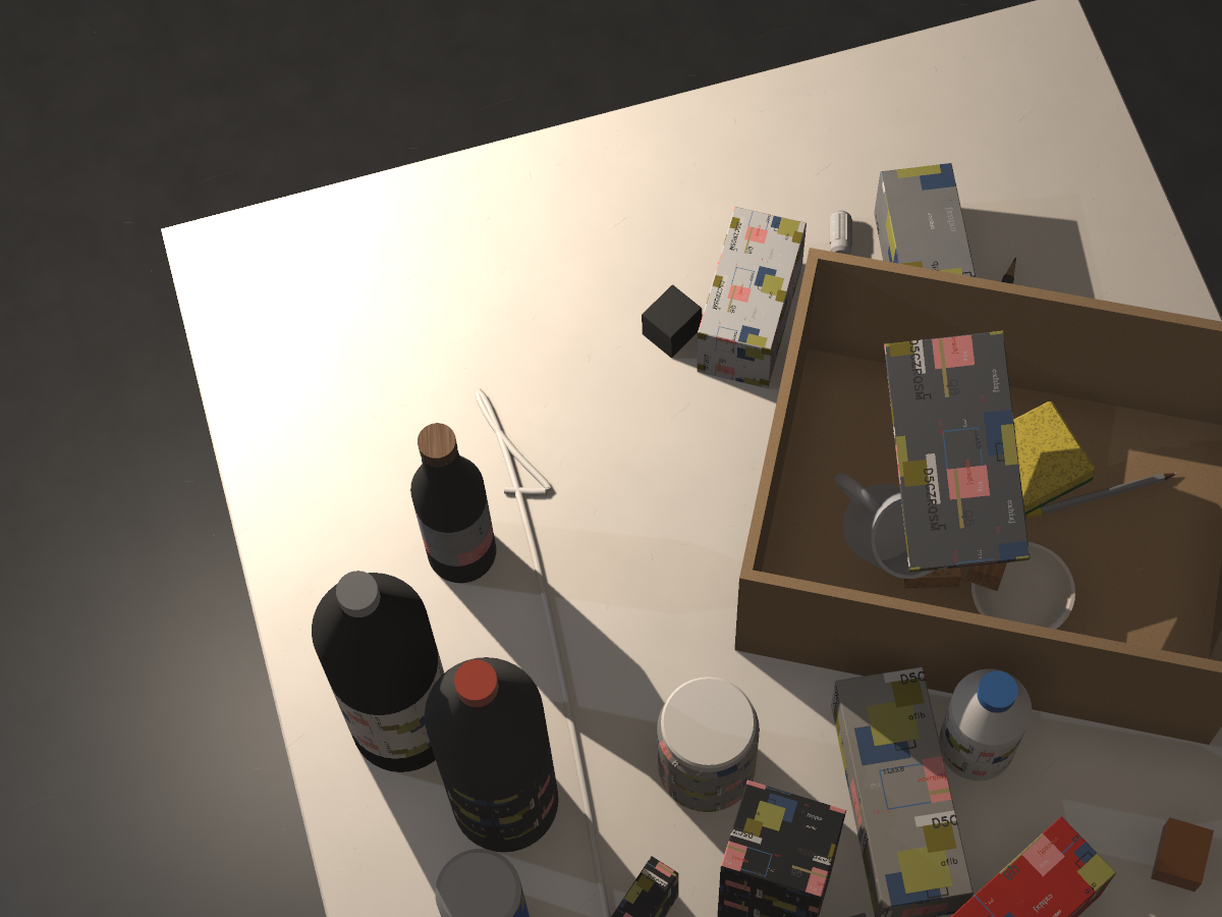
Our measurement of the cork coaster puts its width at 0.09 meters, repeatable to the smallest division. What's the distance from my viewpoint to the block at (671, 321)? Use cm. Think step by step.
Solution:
Actual size ≈ 5.0 cm
Edges: (652, 340), (691, 301)
Size in pixels = sqrt((691 - 652)^2 + (340 - 301)^2) = 55 px
Focal length ≈ 2340 px
Depth = focal length * actual size / size in pixels = 2340 * 5.0 / 55 = 212.7 cm
